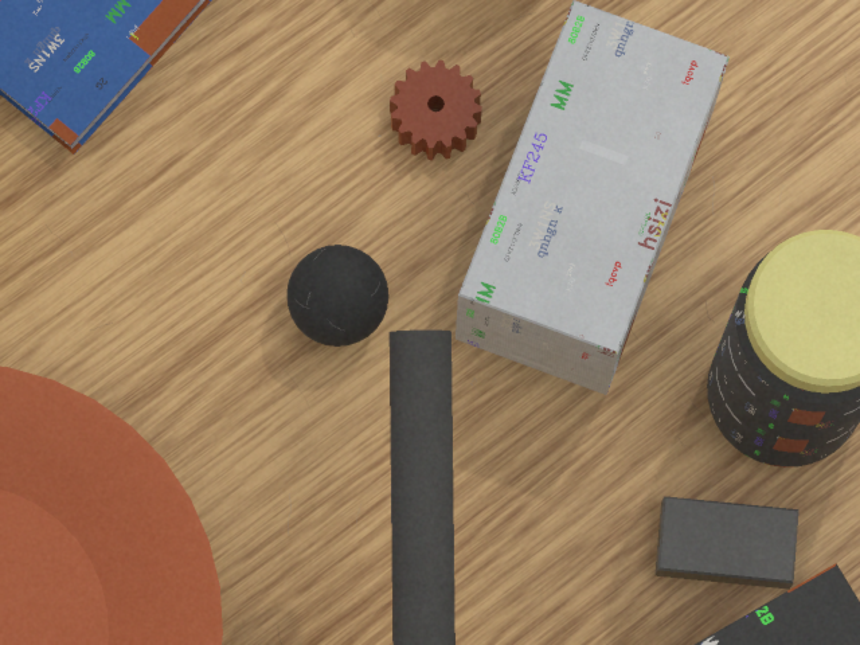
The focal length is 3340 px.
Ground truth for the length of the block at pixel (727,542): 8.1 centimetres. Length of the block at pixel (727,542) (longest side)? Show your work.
Actual size = 8.1 cm (your figure)
So the length is 8.1 cm.
